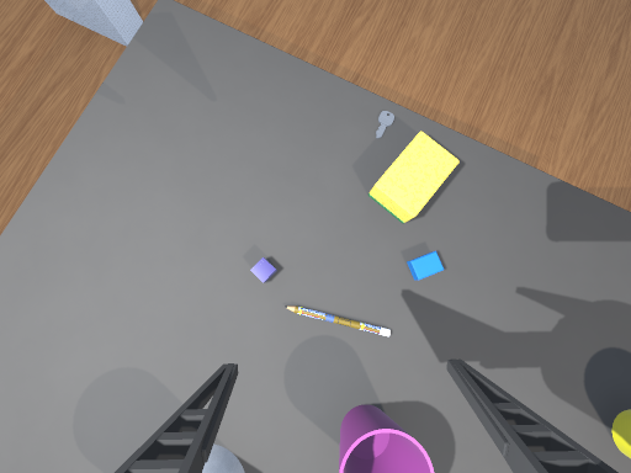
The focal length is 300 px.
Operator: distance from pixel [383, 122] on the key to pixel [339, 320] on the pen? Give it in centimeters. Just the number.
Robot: 24.9
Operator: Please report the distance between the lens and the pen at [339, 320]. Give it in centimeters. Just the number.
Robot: 33.7
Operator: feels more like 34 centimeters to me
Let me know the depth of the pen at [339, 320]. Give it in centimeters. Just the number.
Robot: 33.7
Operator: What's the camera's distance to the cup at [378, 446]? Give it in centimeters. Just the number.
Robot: 32.3
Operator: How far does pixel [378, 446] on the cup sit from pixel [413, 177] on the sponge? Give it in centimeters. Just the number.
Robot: 29.1
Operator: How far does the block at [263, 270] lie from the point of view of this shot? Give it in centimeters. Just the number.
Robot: 33.1
